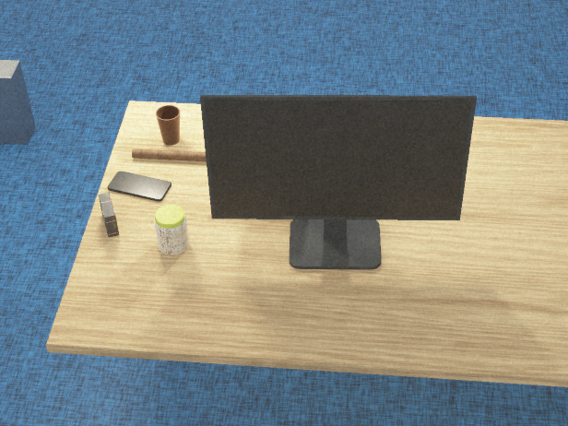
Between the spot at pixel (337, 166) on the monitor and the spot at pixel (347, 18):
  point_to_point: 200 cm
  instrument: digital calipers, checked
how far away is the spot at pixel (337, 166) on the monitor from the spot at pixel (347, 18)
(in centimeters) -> 200 cm
